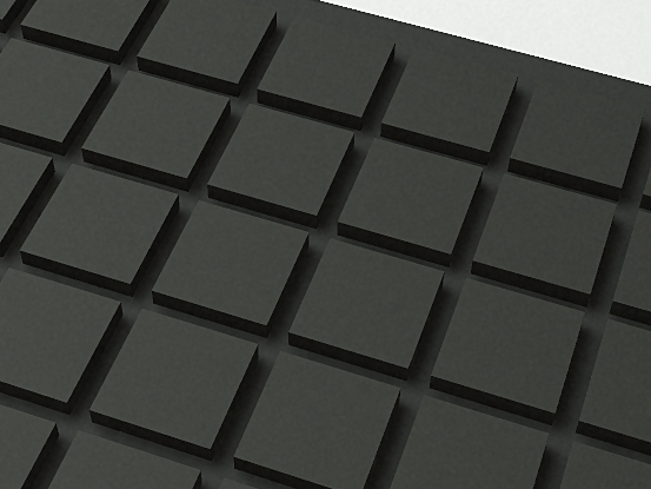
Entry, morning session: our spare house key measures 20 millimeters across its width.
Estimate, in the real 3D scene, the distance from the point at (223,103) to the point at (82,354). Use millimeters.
46 millimeters
